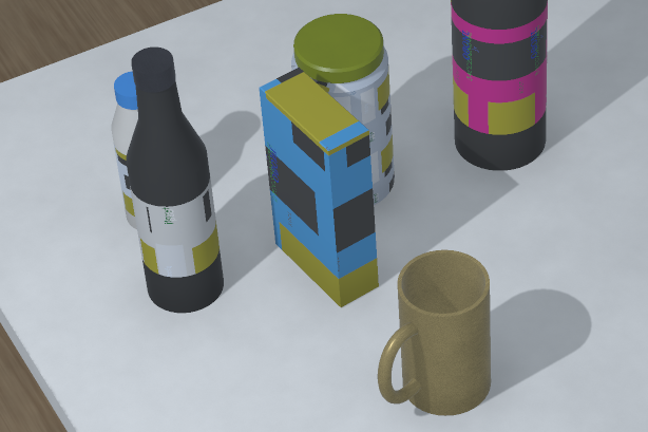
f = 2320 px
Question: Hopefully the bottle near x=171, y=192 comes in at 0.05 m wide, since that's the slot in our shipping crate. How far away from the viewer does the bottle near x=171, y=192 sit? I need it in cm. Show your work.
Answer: True span ≈ 5.9 cm
Edges: (129, 186), (209, 173)
Span in pixels = sqrt((209 - 129)^2 + (186 - 173)^2) = 81 px
Depth = focal length * true span / span in pixels = 2320 * 5.9 / 81 = 169.0 cm
